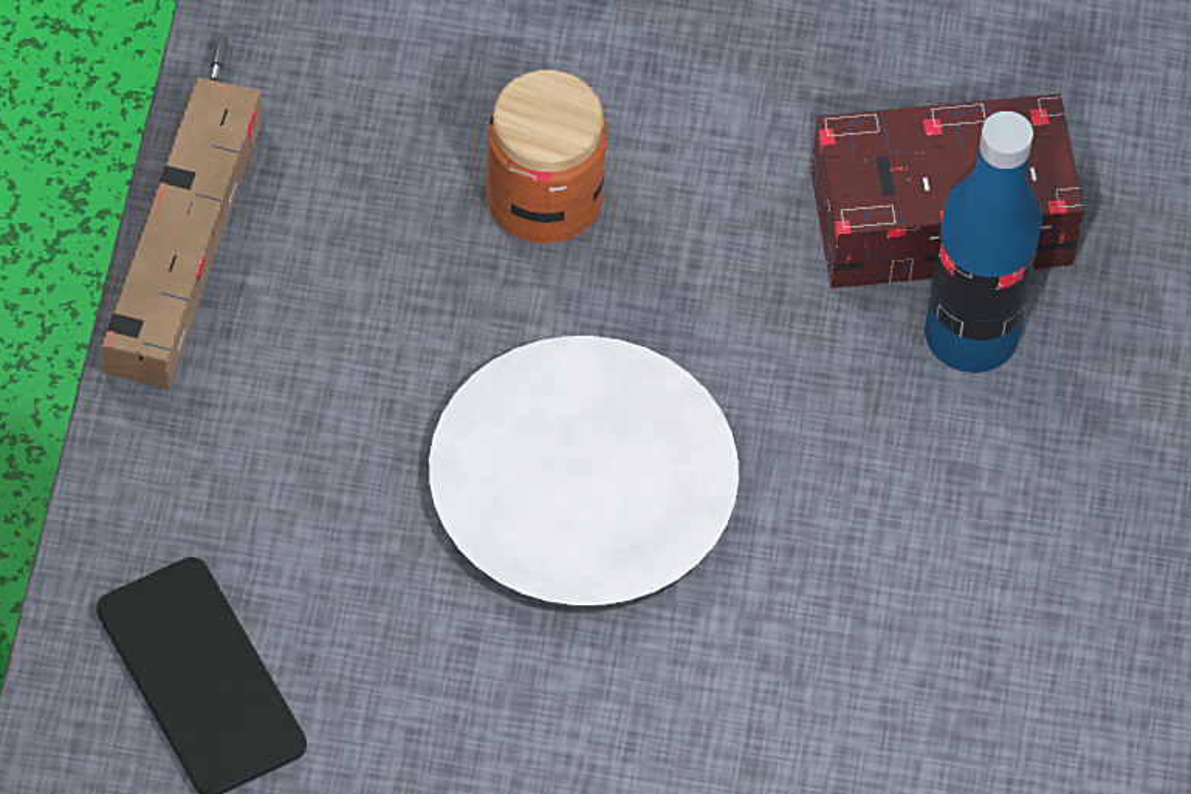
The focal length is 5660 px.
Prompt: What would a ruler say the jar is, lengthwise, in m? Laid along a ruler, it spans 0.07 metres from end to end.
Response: 0.07 metres

